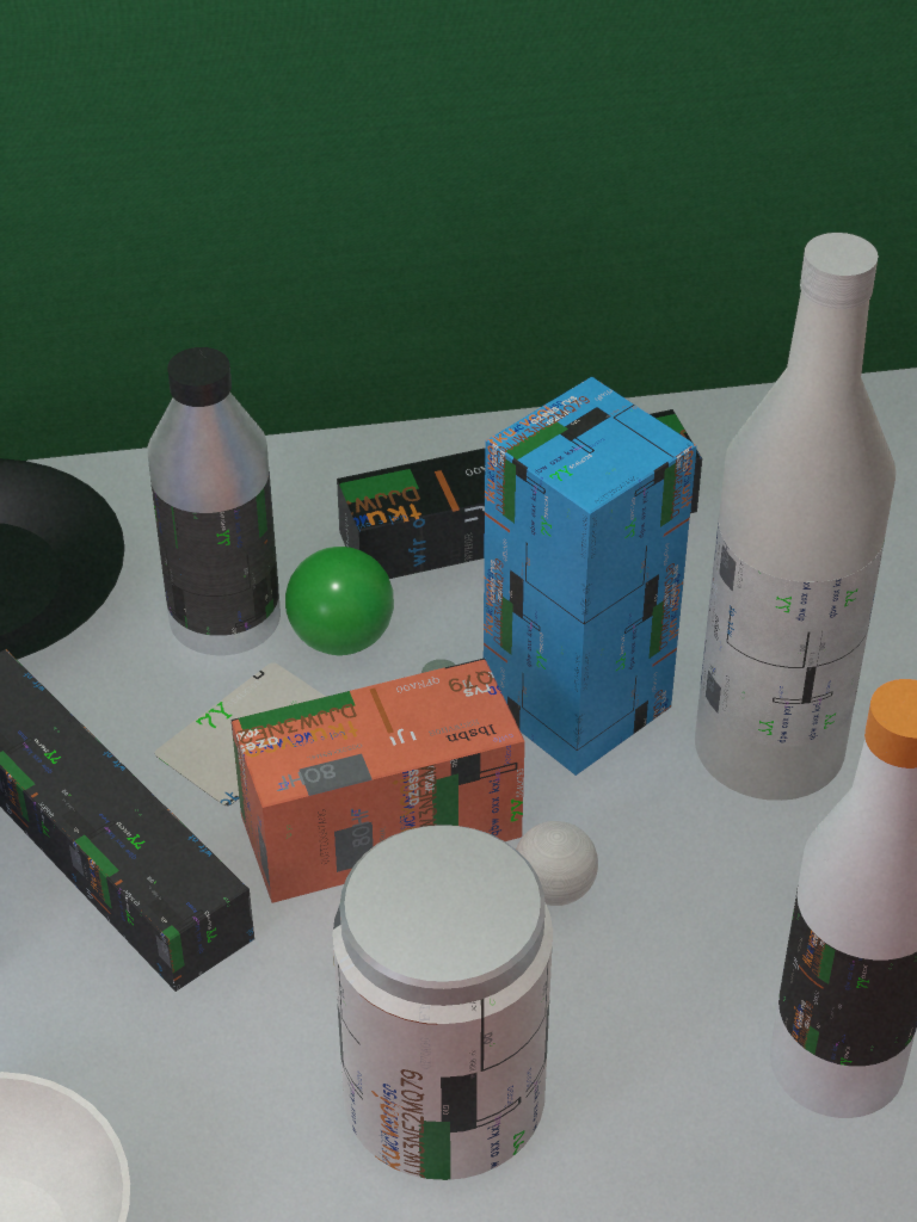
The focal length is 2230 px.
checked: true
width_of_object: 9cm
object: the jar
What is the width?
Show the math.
True size ≈ 9.0 cm (given)
There's nothing to calculate: the width is 9.0 cm.
